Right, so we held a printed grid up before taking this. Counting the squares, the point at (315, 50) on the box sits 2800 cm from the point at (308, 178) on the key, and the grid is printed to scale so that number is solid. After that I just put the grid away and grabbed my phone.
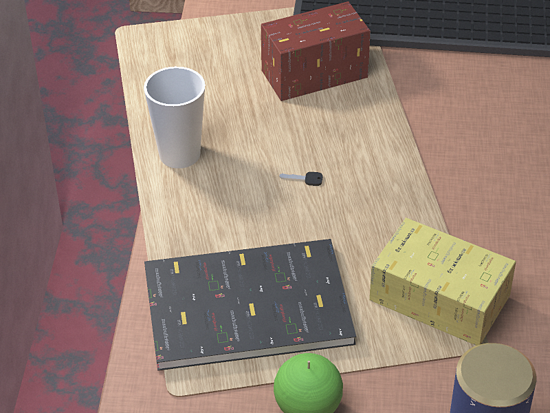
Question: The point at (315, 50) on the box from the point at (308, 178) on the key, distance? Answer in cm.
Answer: It looks closer to 17 cm, so I'd double-check that 2800 cm.

